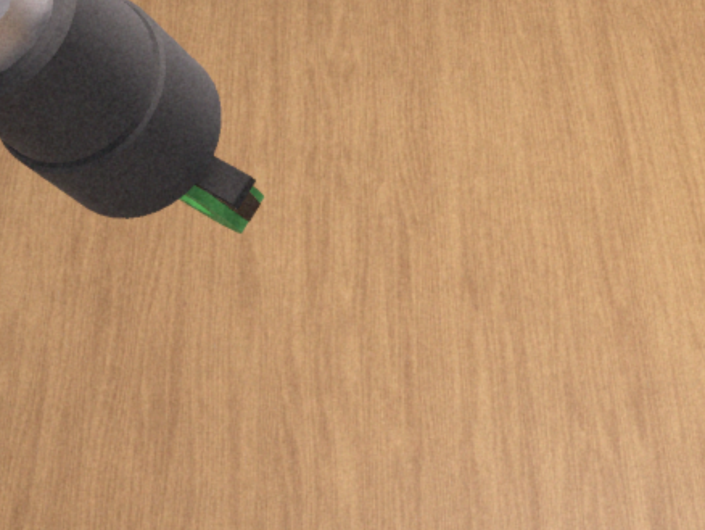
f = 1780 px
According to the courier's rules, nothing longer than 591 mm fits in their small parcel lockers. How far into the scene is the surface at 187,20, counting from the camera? Roughly 2307 mm.
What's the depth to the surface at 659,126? It's 2270 mm away.
